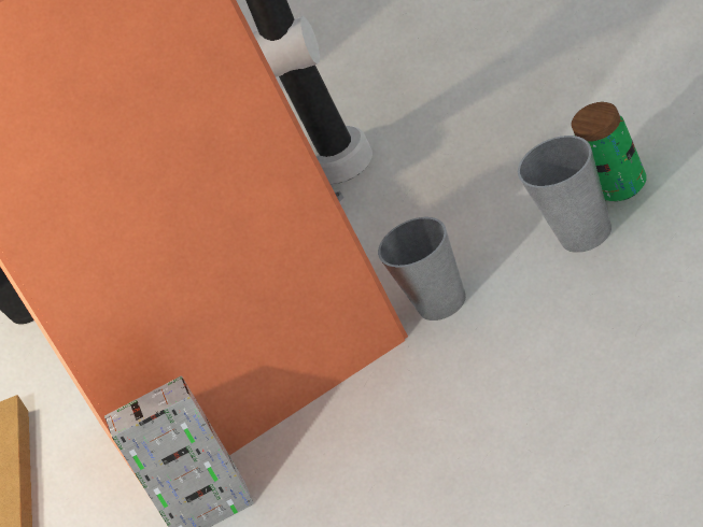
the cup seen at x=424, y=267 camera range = 2.93 m
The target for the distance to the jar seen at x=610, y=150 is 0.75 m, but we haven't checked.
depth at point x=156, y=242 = 2.79 m
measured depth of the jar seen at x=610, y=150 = 2.98 m
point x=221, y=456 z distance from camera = 2.83 m
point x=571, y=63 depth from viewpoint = 3.28 m
